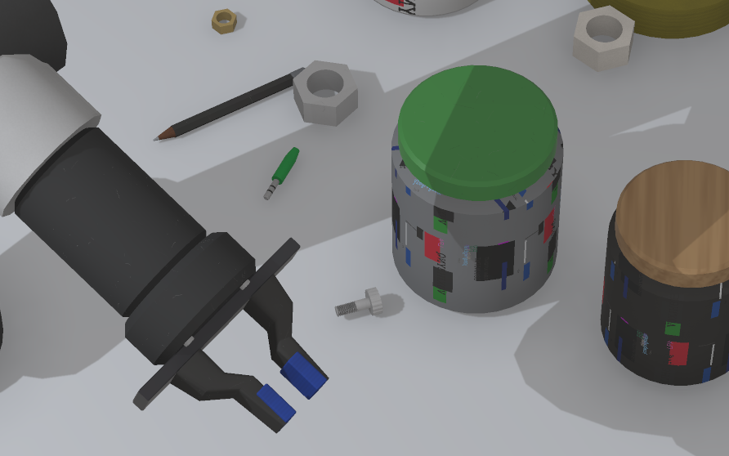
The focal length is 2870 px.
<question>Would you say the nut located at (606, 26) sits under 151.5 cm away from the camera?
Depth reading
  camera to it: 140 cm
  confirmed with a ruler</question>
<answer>Yes.</answer>
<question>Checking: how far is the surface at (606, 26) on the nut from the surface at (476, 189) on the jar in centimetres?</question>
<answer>I get 20.1 cm.</answer>
